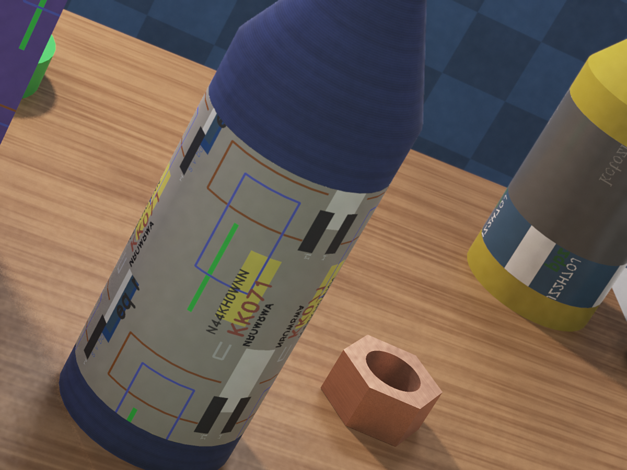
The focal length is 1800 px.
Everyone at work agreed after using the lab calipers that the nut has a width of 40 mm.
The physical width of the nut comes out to 40 mm.
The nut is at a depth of 663 mm.
